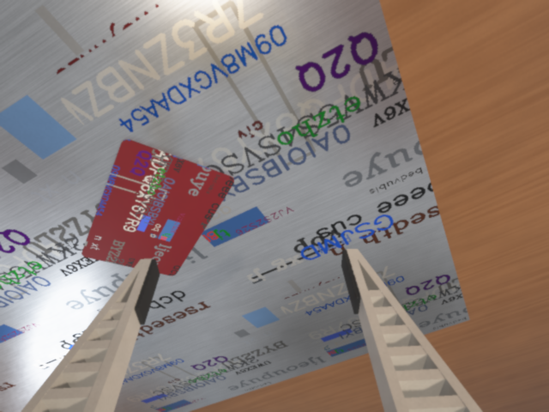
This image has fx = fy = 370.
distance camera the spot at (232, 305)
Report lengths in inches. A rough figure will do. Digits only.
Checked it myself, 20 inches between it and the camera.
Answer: 20
